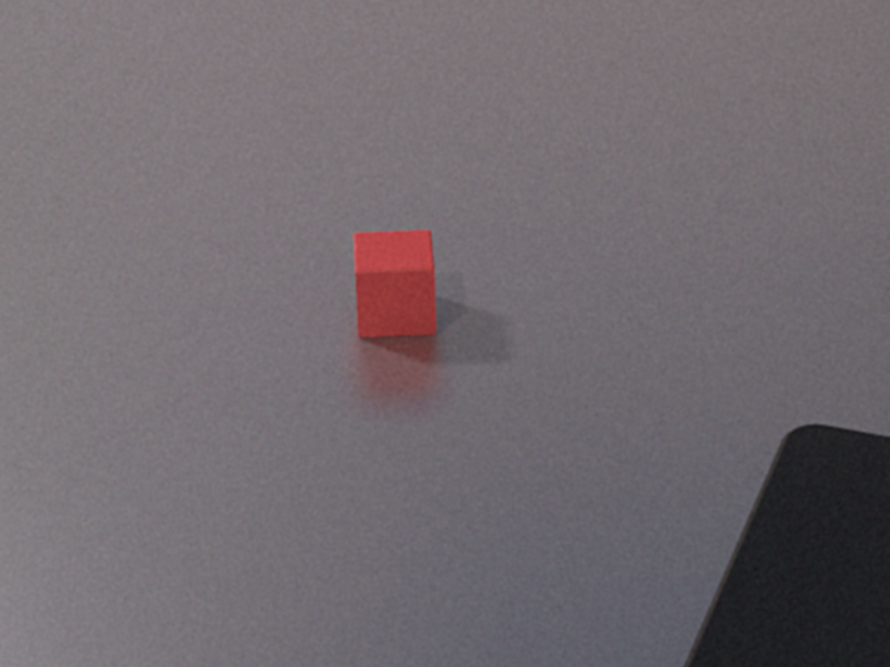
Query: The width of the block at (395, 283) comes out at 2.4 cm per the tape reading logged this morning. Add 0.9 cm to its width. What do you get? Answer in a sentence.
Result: That would be 3.3 cm.
